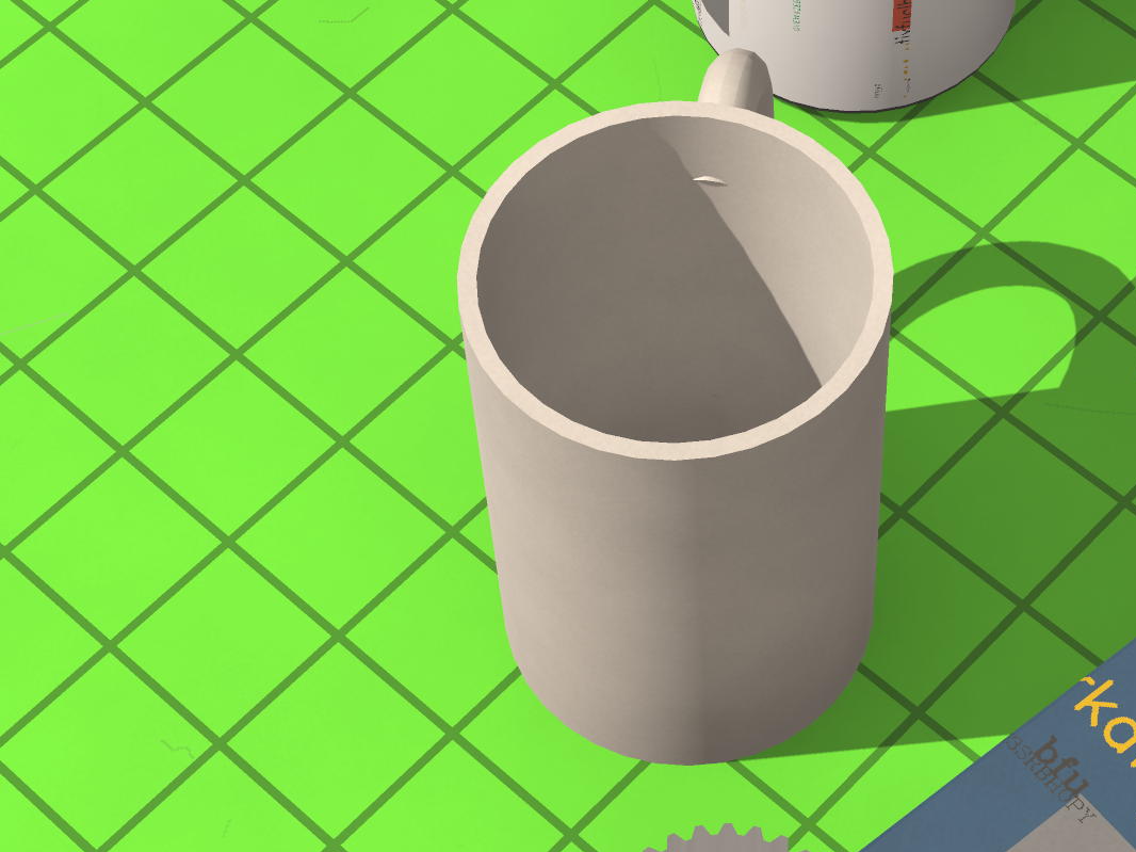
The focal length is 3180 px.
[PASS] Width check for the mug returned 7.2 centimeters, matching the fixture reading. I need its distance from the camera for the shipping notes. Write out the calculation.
Actual span ≈ 7.2 cm (as stated)
Opposite edges: (479, 441), (886, 382)
Span in the image = √((886 − 479)² + (441 − 382)²) = 411 px
Distance from the camera = focal length × actual span ÷ span in the image = 3180 × 7.2 ÷ 411 = 55.7 cm
